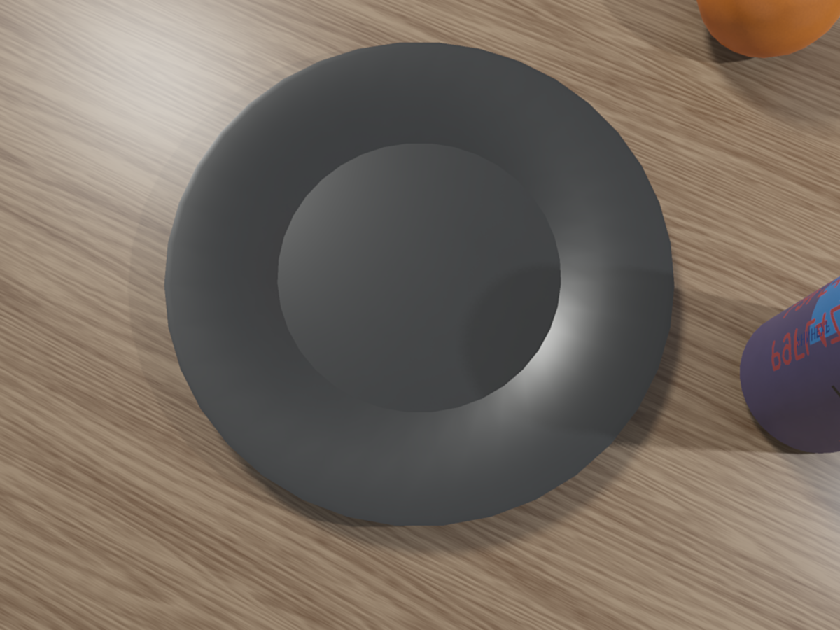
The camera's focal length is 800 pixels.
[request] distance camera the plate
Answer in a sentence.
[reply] The plate sits 14.6 inches from the camera.
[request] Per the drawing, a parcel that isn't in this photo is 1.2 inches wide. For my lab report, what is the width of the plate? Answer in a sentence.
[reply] The plate measures 9 inches across.
